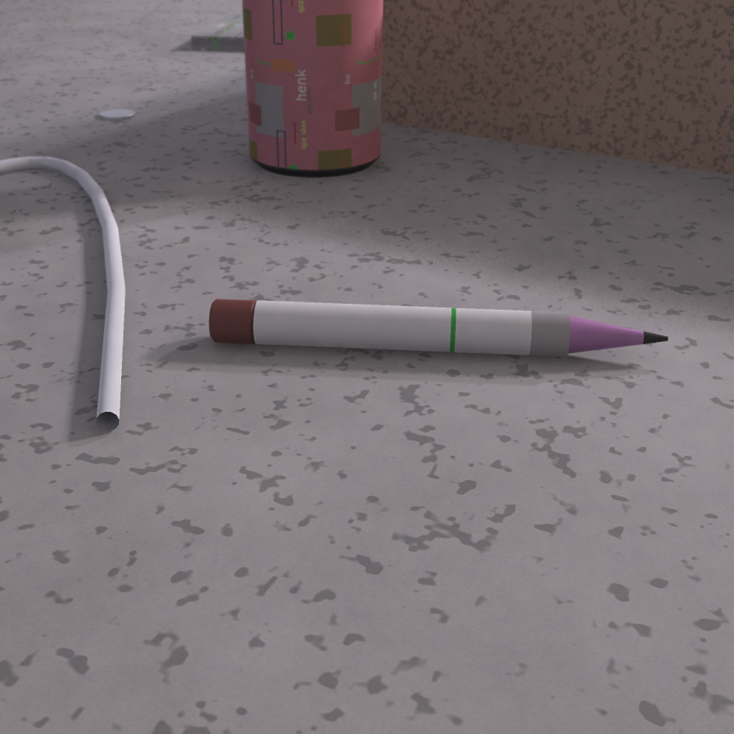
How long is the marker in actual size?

14.1 cm

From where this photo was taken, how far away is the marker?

30.6 cm

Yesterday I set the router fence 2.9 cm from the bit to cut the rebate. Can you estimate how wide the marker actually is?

1.3 cm

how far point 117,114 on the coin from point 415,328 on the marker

35 cm

